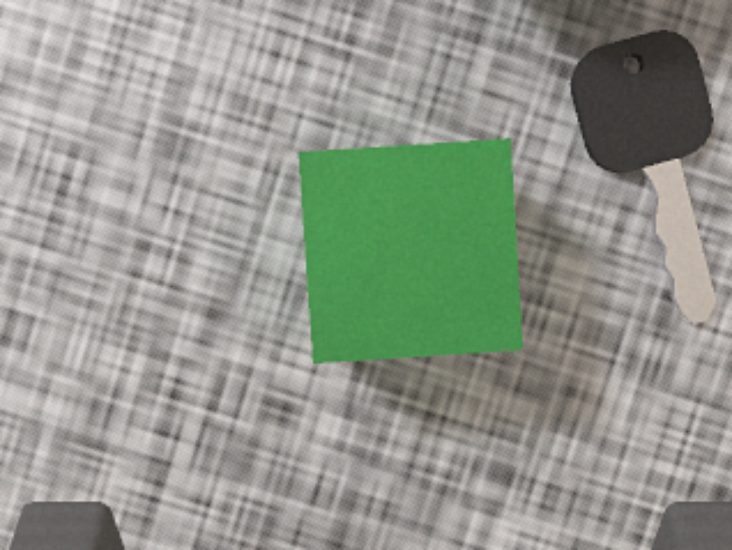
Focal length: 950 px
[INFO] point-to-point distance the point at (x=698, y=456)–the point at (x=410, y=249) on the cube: 3.1 inches
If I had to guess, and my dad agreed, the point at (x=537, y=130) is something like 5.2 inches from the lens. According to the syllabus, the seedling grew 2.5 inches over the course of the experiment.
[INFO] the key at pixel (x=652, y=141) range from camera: 7.3 inches
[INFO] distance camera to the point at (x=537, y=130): 7.4 inches
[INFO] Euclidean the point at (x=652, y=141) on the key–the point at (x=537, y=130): 0.9 inches
